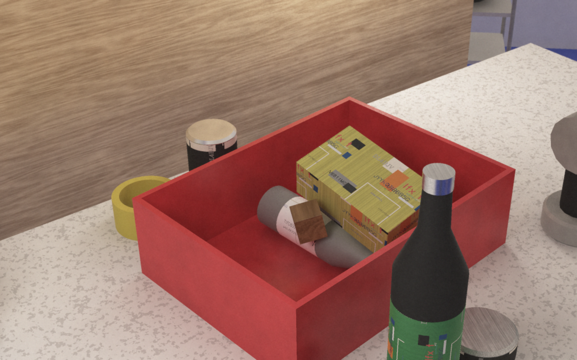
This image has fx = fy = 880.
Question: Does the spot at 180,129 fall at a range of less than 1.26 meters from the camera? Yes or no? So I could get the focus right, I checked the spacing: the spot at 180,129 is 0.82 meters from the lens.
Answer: Yes.

